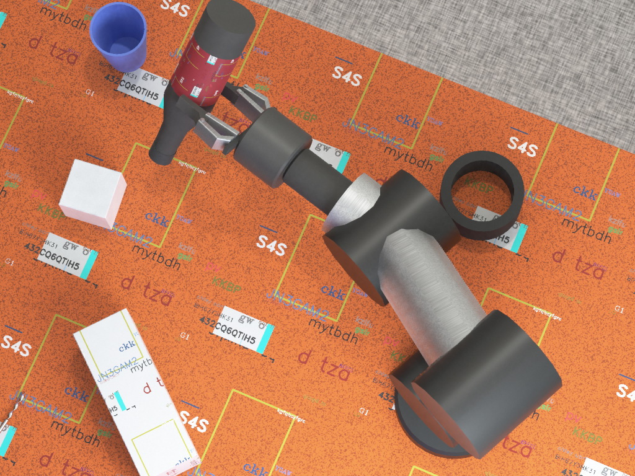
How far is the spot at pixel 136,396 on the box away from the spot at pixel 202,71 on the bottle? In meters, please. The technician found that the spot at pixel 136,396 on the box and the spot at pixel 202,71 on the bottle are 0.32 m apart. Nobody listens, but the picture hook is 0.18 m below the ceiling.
0.32 m
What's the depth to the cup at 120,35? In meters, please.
2.06 m
